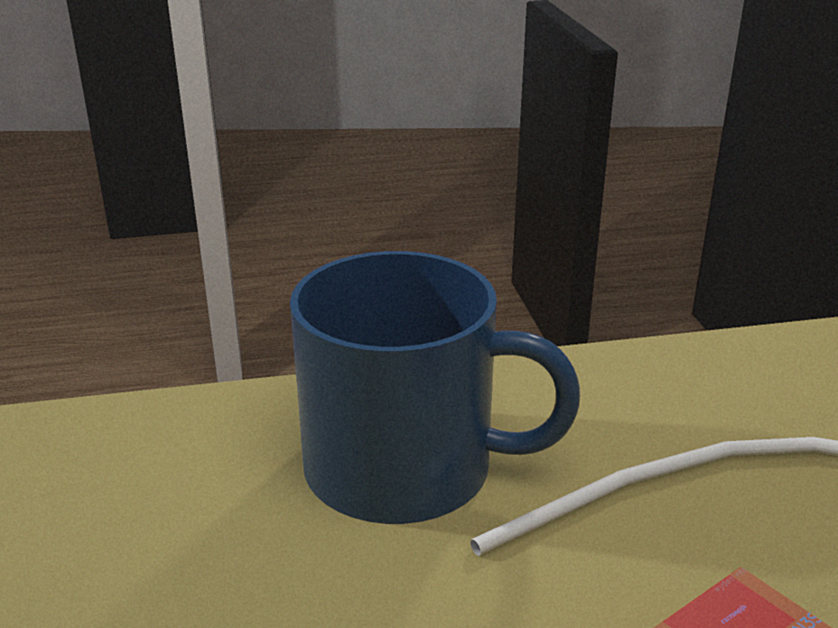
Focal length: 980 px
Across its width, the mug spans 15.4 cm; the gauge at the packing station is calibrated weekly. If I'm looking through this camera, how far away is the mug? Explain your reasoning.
Actual span = 15.4 cm (from the question)
Opposite edges: (298, 395), (575, 373)
Apparent span = sqrt((575 - 298)^2 + (395 - 373)^2) = 278 px
Distance = focal length * actual span / apparent span = 980 * 15.4 / 278 = 54.3 cm
